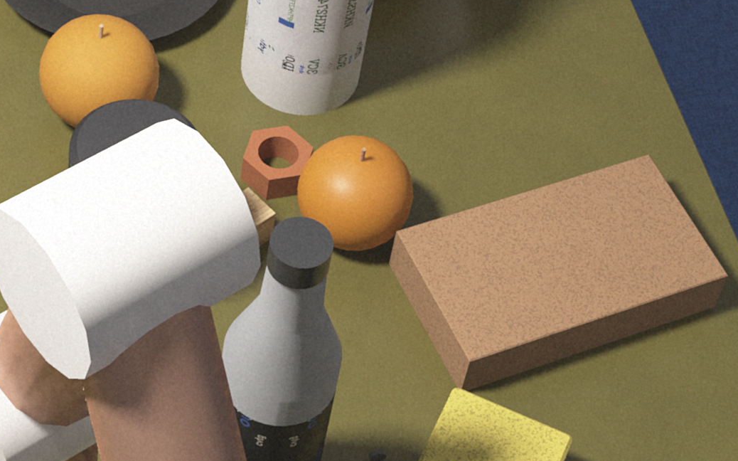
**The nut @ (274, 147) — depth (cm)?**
approx. 132.1 centimeters

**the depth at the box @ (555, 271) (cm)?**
approx. 126 centimeters

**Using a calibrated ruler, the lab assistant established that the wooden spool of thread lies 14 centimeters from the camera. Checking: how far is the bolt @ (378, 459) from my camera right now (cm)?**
approx. 120.2 centimeters

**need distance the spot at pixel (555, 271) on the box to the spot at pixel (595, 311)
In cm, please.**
approx. 3.5 centimeters

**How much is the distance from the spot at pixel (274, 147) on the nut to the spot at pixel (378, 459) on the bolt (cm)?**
approx. 22.4 centimeters

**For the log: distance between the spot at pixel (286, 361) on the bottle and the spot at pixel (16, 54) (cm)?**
approx. 39.4 centimeters

